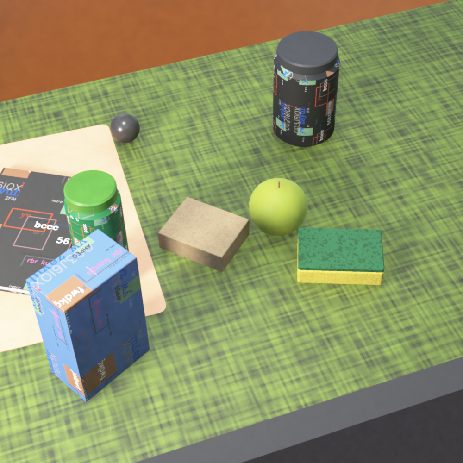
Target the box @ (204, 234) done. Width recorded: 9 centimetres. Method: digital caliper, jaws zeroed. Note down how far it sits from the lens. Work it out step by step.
Actual size = 9.0 cm, as given
Endpoints: (168, 219), (239, 247)
Apparent size = sqrt((239 - 168)**2 + (247 - 219)**2) = 76 px
Focal length ~ 910 px
Distance = focal length * actual size / apparent size = 910 * 9.0 / 76 = 107.8 cm
